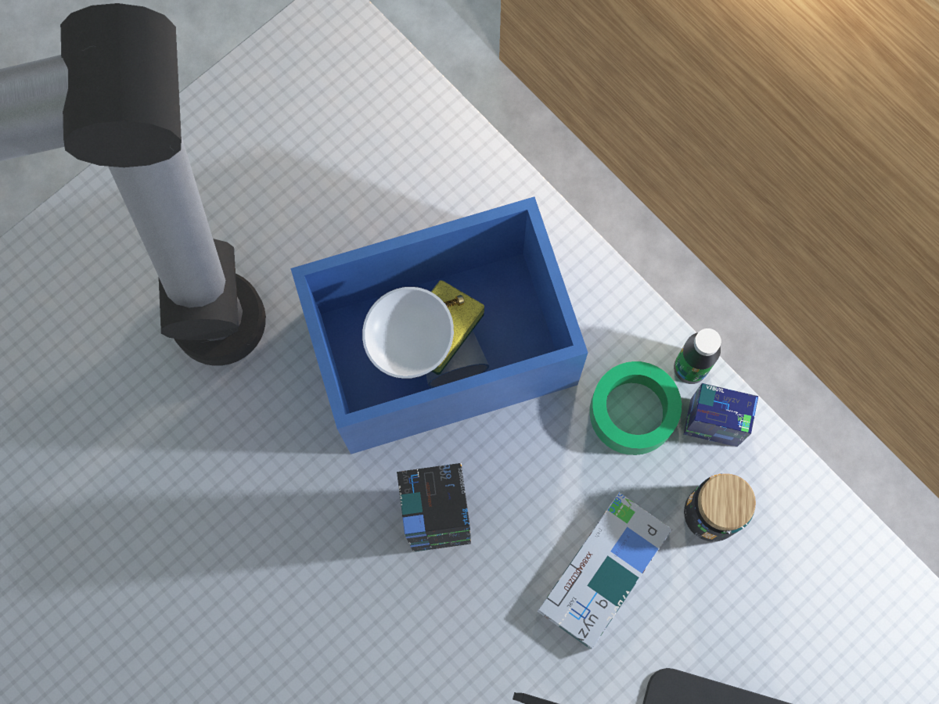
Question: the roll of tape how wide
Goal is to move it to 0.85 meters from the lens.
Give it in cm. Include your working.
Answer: Depth ≈ 166.3 cm
Edge pixels: (597, 383), (672, 432)
Size in pixels = sqrt((672 - 597)^2 + (432 - 383)^2) = 90 px
Focal length ≈ 1350 px
Actual size = depth * size in pixels / focal length = 166.3 * 90 / 1350 = 11.1 cm
